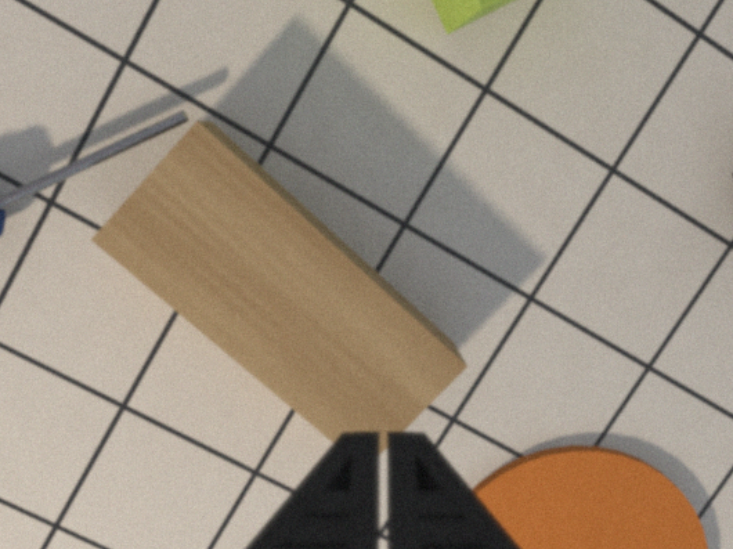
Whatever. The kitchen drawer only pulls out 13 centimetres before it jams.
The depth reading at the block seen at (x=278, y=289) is 18 centimetres.
